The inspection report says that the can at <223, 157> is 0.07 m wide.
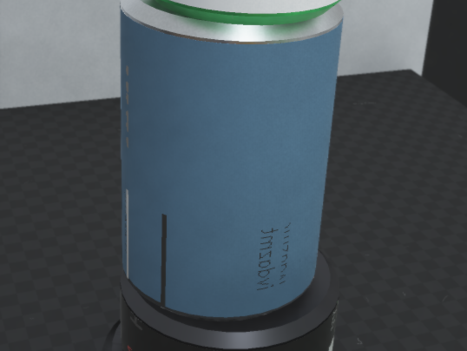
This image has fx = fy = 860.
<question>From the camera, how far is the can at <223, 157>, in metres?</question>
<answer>0.27 m from the camera.</answer>
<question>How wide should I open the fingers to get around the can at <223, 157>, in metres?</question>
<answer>0.07 m wide.</answer>
